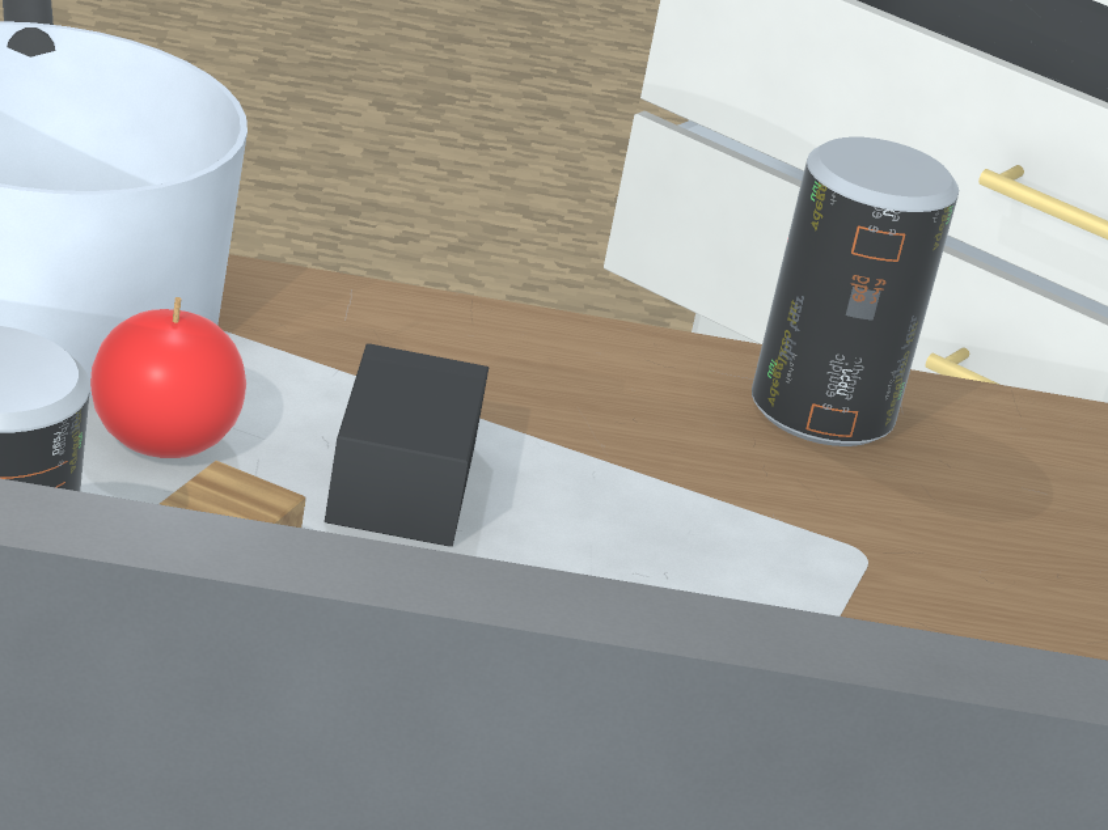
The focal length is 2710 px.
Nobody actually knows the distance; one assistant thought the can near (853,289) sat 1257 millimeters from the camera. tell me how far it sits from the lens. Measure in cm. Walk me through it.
Actual size ~ 13.4 cm
Edge pixels: (816, 442), (891, 141)
Size in pixels = sqrt((891 - 816)**2 + (442 - 141)**2) = 310 px
Distance = focal length * actual size / size in pixels = 2710 * 13.4 / 310 = 117.1 cm
